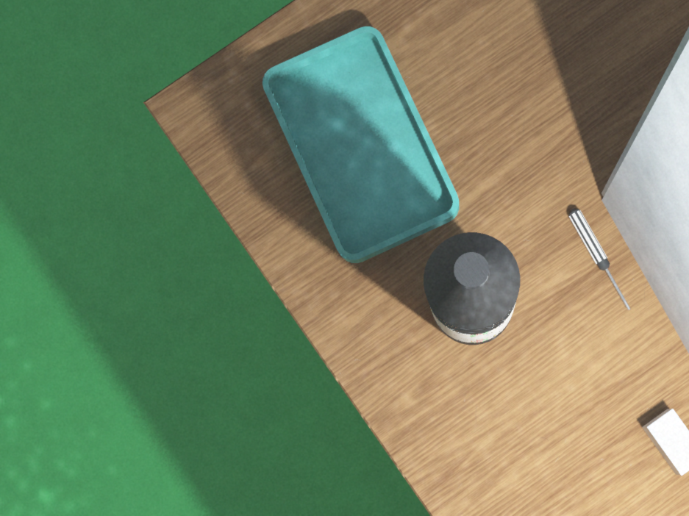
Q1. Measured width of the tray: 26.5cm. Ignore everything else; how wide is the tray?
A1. 26.5cm

